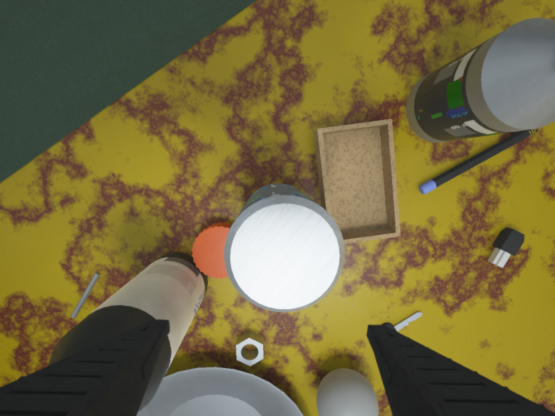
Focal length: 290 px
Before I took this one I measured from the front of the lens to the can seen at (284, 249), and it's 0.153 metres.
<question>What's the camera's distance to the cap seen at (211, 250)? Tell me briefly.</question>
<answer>Measured from the camera, the cap seen at (211, 250) is 0.258 metres away.</answer>
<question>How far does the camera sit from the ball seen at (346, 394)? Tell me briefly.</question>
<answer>The camera is separated from the ball seen at (346, 394) by 0.253 metres.</answer>
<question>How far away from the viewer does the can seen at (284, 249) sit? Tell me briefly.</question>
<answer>Measured from the camera, the can seen at (284, 249) is 0.153 metres away.</answer>
